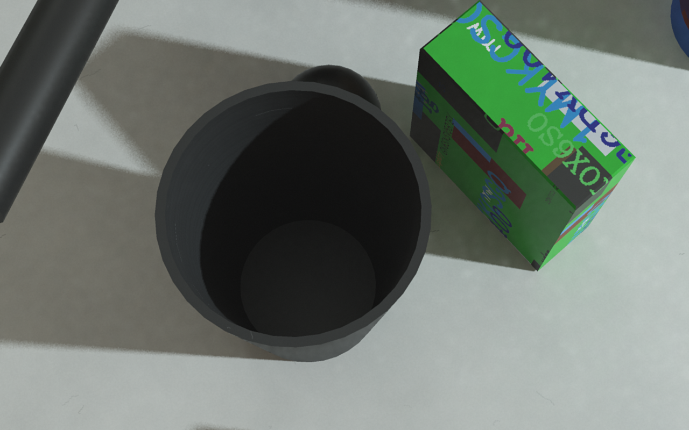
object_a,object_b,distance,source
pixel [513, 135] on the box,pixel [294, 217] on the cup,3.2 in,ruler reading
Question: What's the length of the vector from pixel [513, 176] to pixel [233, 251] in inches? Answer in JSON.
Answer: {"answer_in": 3.2}

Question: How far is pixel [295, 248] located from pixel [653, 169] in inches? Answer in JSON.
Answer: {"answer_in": 4.2}

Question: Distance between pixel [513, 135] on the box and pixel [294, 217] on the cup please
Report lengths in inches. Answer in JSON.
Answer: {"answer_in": 3.2}

